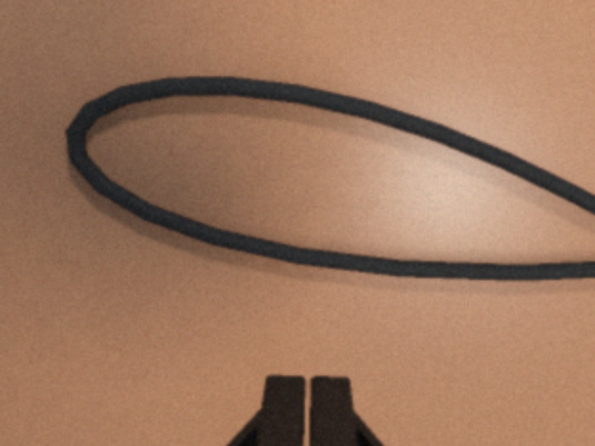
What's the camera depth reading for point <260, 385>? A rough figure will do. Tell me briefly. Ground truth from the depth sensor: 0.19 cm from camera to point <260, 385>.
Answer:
I think there's been a mix-up: it looks like 0.19 m, not 0.19 cm.
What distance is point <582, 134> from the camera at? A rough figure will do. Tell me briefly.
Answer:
About 0.16 m.
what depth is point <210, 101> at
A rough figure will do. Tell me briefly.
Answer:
Point <210, 101> sits about 0.16 m away.
